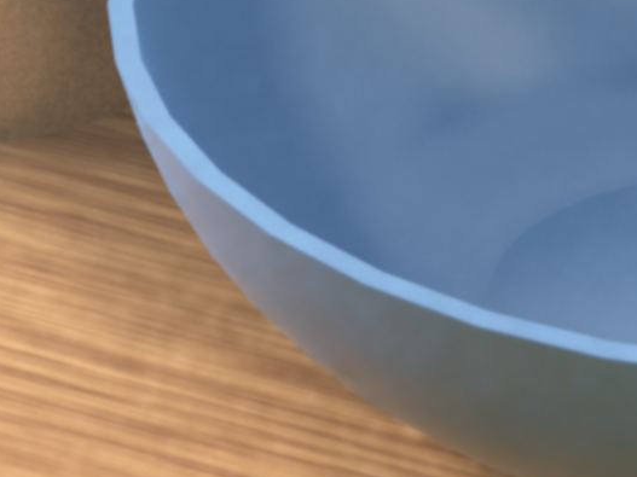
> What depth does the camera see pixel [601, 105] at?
approximately 47.4 cm
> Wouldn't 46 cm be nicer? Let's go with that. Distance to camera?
approximately 47.4 cm
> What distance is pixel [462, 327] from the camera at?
approximately 35.7 cm
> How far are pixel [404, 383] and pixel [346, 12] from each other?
approximately 10.1 cm
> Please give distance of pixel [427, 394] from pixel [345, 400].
approximately 5.7 cm
